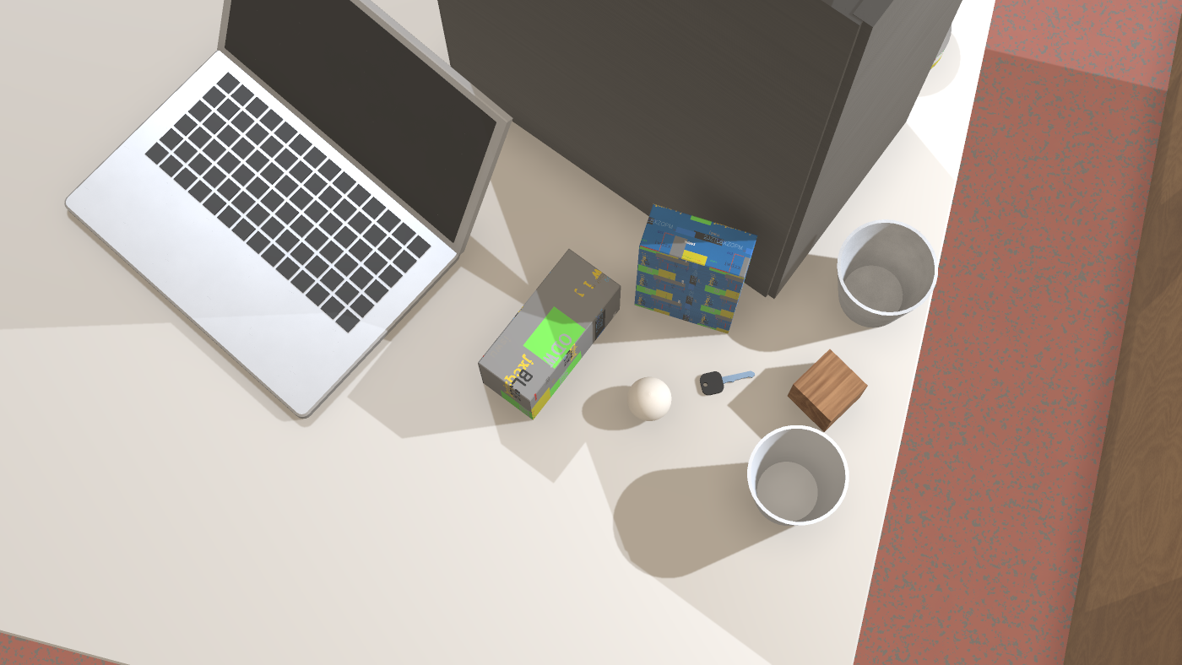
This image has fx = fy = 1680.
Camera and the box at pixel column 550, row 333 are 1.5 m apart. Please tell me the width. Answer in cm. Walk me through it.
Depth ~ 150.0 cm (your figure)
Opposite edges: (520, 309), (581, 357)
Span in pixels = sqrt((581 - 520)**2 + (357 - 309)**2) = 78 px
Physical span = depth * span in pixels / focal length = 150.0 * 78 / 1680 = 7.0 cm
